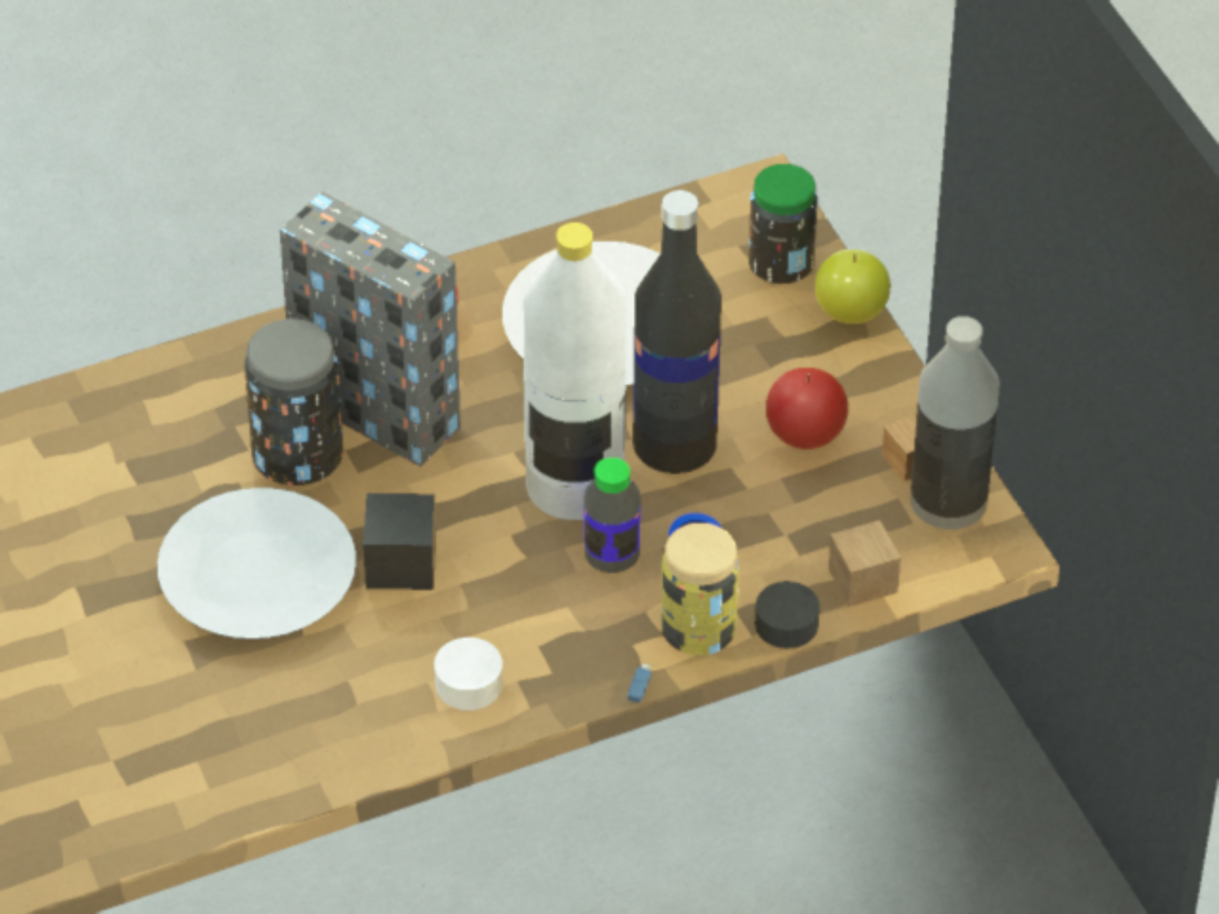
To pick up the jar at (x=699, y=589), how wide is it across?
0.06m.
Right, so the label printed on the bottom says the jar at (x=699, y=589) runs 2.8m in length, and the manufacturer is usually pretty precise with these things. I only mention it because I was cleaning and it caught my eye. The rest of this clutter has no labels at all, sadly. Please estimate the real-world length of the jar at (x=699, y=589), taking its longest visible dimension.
I think there's been a mix-up: it looks like 0.12m, not 2.8m.
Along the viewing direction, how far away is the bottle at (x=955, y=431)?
3.85m.
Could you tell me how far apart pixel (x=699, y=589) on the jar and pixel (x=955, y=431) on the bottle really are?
0.27m.
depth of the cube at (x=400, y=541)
3.85m.
